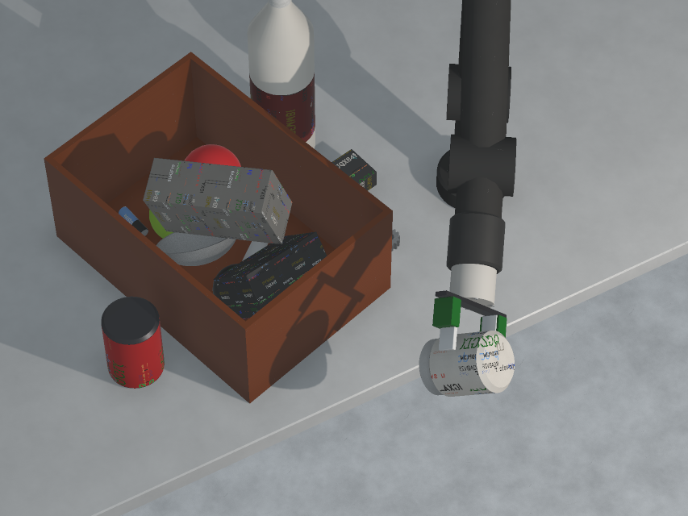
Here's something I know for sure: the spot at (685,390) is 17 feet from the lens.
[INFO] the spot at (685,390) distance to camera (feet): 17
